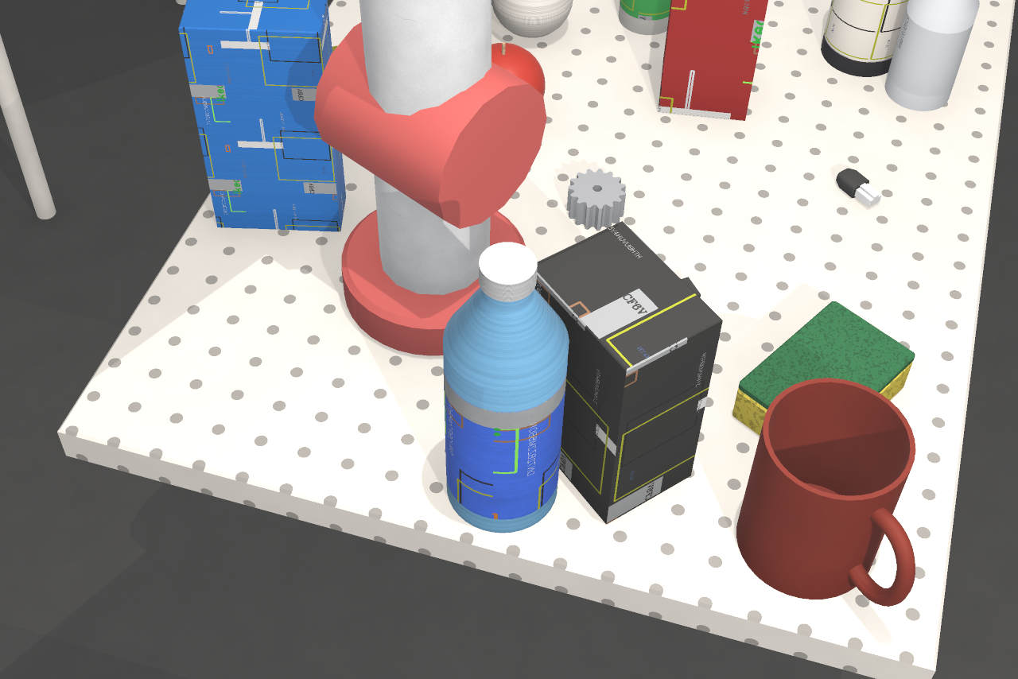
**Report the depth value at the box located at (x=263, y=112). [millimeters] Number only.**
931

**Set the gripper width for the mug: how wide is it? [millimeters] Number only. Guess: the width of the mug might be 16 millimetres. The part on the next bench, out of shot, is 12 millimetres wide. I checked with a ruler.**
85

